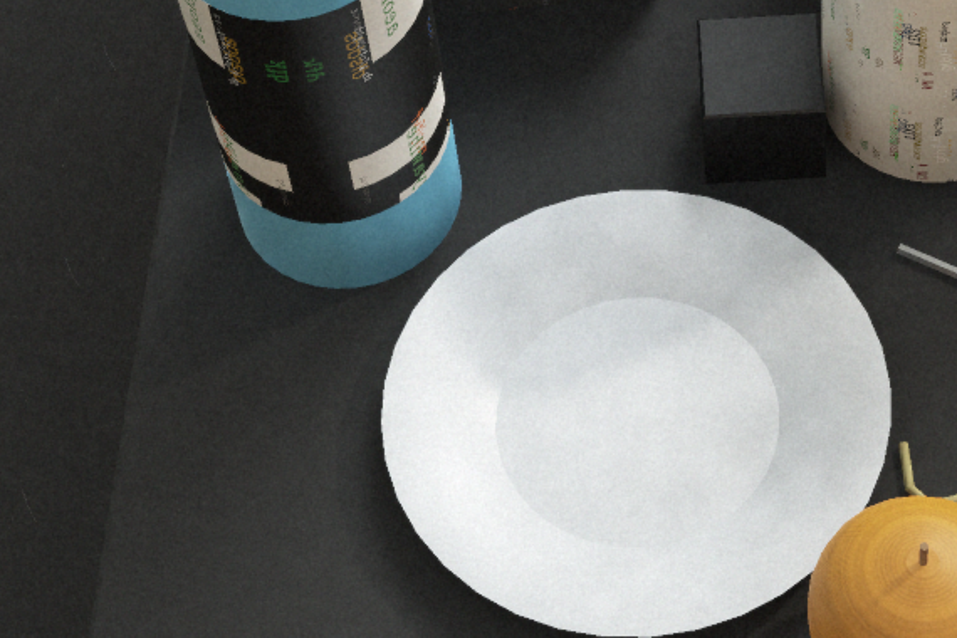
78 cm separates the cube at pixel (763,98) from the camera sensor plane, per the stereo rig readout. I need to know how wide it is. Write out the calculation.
Distance = 78.0 cm (given)
Edges: (702, 101), (823, 94)
Size in the image = sqrt((823 - 702)**2 + (101 - 94)**2) = 121 px
Focal length ~ 3090 px
Physical size = distance * size in the image / focal length = 78.0 * 121 / 3090 = 3.1 cm
